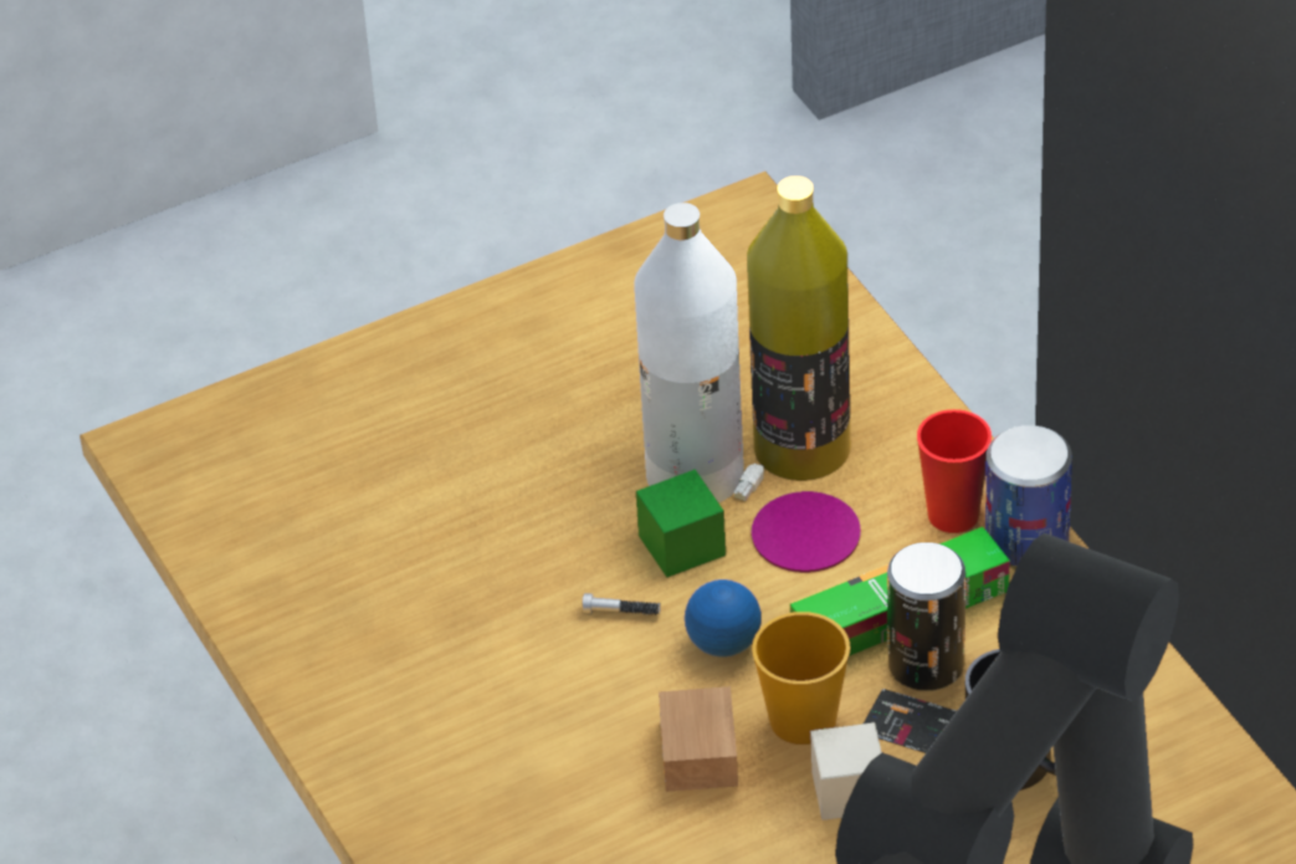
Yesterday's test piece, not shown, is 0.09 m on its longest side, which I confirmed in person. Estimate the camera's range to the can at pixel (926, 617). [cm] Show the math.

Actual span ≈ 13.1 cm
Endpoints: (926, 543), (926, 690)
Span in the image = 690 − 543 = 147 px
Focal length ≈ 4290 px
Distance from the camera = focal length × actual span ÷ span in the image = 4290 × 13.1 ÷ 147 = 382.3 cm
